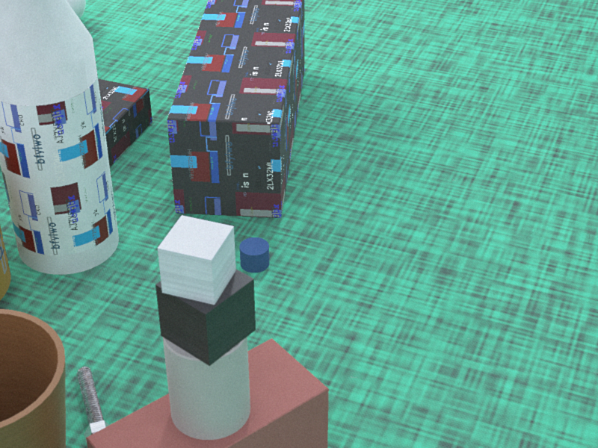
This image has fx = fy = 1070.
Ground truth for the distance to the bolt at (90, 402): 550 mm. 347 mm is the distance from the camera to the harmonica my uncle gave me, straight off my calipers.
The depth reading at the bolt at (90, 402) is 550 mm.
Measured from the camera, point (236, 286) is 447 mm away.
